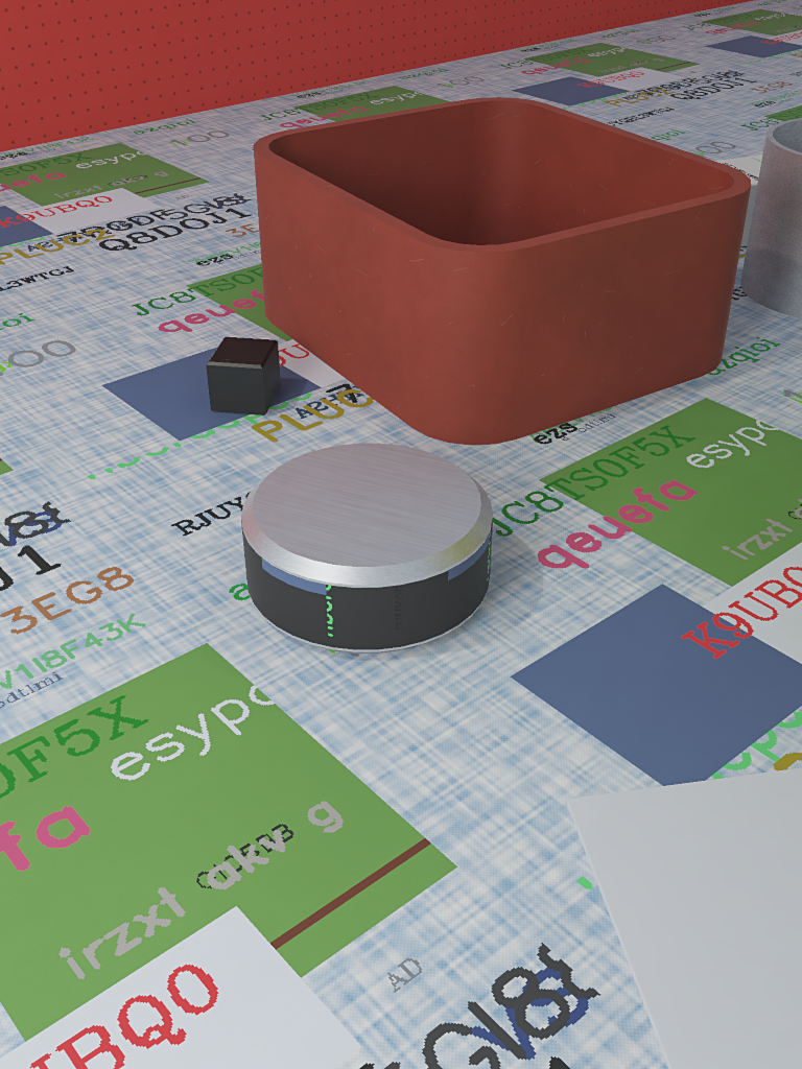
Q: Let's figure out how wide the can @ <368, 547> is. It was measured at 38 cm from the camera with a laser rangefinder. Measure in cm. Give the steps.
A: Depth ≈ 38.0 cm (given)
Endpoints: (243, 548), (491, 548)
Span in the image = 491 − 243 = 248 px
Focal length ≈ 1160 px
Physical span = depth × span in the image ÷ focal length = 38.0 × 248 ÷ 1160 = 8.1 cm
